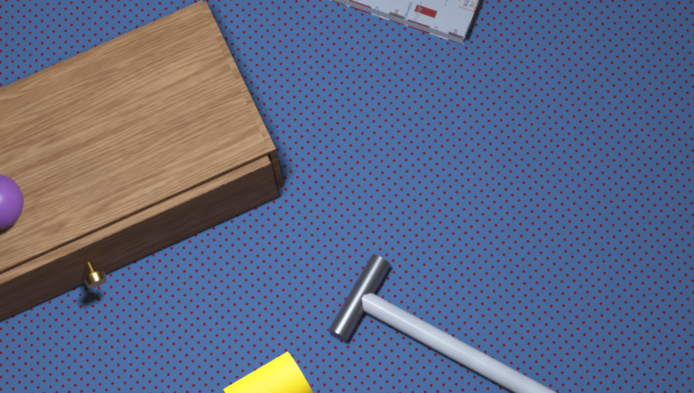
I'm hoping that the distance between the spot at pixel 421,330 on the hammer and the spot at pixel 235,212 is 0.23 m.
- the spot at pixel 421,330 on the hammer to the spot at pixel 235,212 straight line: 0.28 m.
